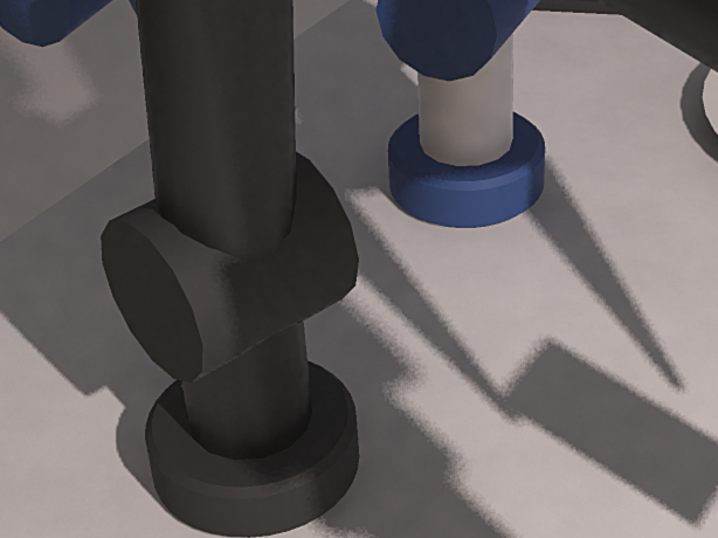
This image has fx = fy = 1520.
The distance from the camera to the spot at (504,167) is 93 centimeters.
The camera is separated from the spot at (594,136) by 101.7 centimeters.
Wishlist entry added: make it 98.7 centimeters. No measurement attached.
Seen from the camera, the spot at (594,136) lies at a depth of 101.7 centimeters.
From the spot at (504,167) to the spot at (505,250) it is 5.2 centimeters.
